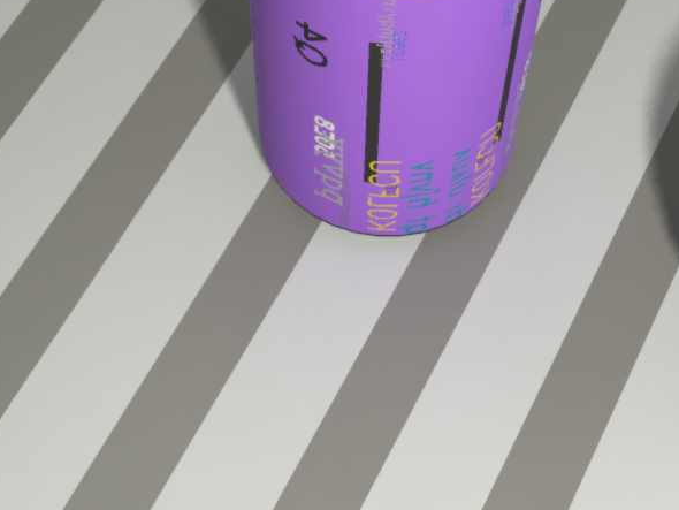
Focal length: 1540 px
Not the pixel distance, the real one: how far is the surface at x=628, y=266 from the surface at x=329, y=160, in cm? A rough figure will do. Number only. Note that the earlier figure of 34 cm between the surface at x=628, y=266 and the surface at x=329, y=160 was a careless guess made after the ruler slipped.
8
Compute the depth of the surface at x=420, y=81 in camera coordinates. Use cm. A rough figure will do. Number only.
32
